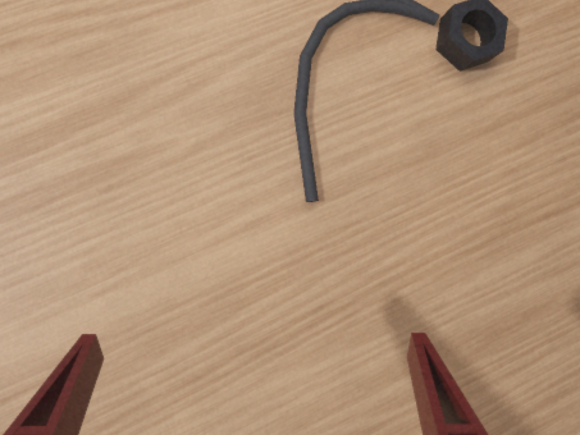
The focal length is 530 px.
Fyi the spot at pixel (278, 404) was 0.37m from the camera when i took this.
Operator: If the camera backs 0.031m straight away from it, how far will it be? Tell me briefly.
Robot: It works out to 0.401m.
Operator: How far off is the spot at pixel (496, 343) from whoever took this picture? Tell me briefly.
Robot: Relative to the camera, the spot at pixel (496, 343) sits at a depth of 0.396m.
